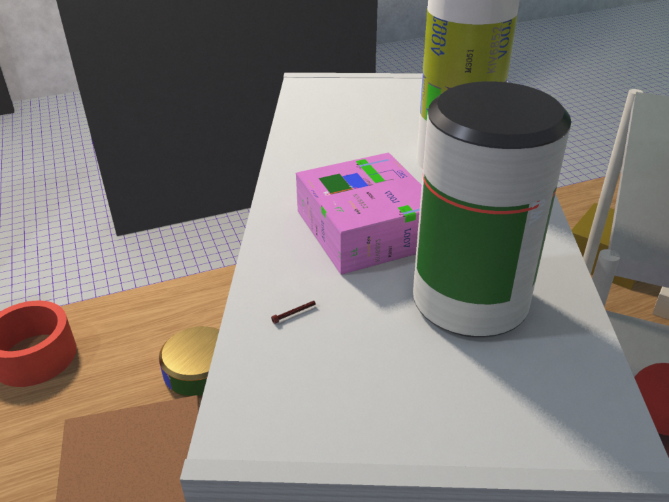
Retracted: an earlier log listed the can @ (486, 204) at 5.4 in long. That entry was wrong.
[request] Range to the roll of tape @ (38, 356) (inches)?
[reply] 29.2
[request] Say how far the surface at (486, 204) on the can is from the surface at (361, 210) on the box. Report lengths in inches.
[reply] 4.4
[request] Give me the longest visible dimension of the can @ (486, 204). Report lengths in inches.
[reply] 5.2
